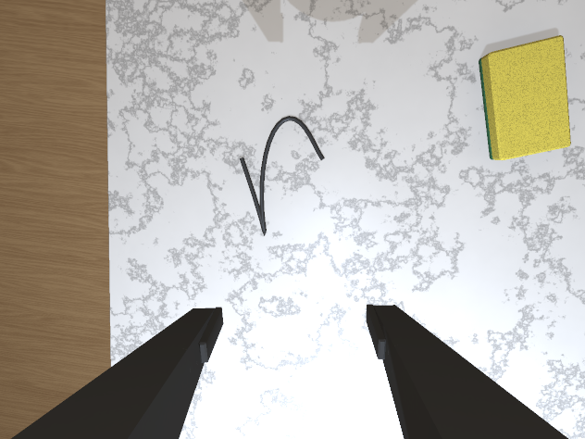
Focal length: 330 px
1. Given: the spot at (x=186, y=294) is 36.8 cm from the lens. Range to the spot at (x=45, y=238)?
101.1 cm
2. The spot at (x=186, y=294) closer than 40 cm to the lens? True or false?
true
